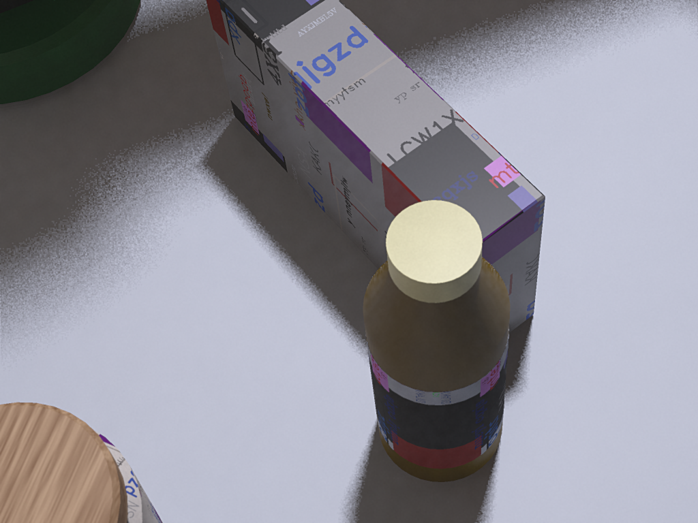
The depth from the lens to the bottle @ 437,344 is 0.448 m.
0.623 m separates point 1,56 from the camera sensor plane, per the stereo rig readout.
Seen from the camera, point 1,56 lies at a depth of 0.623 m.
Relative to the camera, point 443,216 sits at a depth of 0.433 m.
